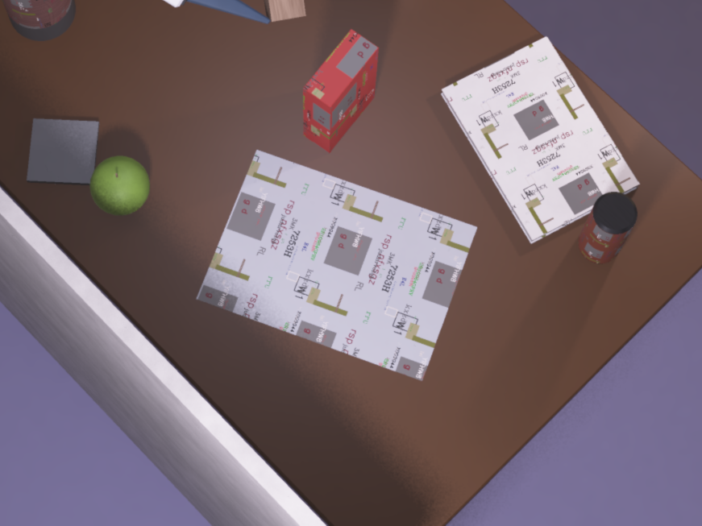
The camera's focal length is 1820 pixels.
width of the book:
0.16 m
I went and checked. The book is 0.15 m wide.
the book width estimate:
0.15 m
